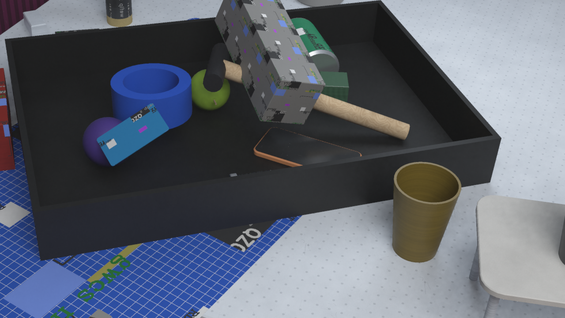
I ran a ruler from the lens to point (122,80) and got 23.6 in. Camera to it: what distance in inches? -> 23.6 in
